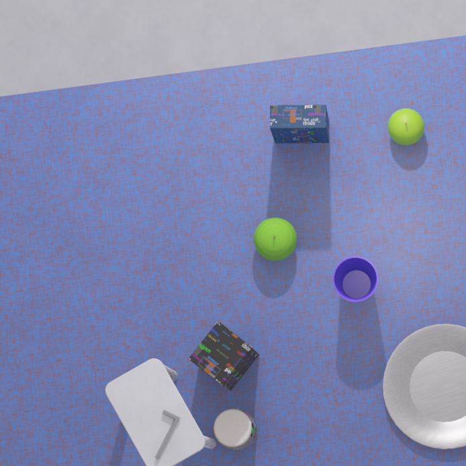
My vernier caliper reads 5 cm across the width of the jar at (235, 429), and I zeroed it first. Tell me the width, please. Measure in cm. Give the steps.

True size = 5.0 cm (from the question)
So the width is 5.0 cm.
